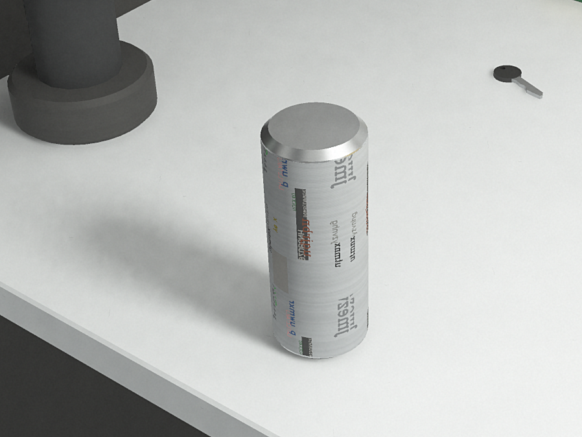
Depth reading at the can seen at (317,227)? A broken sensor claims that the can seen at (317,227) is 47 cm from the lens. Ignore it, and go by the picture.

55.7 cm.

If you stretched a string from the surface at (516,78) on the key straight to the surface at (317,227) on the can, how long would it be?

34.8 cm.

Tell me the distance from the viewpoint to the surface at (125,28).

95 cm.

